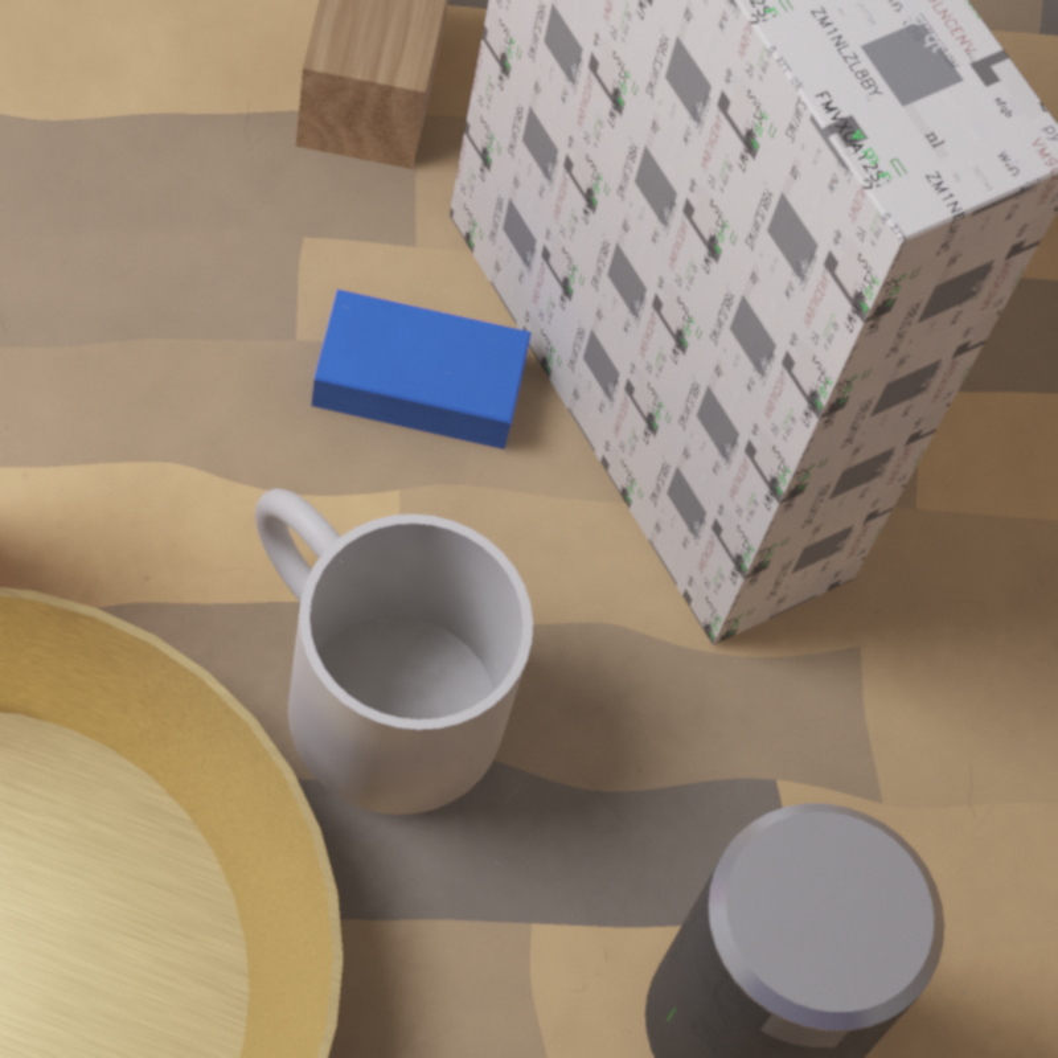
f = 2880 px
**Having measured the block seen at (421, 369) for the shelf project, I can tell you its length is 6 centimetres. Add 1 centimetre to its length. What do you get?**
7 centimetres

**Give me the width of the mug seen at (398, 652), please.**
6.6 centimetres

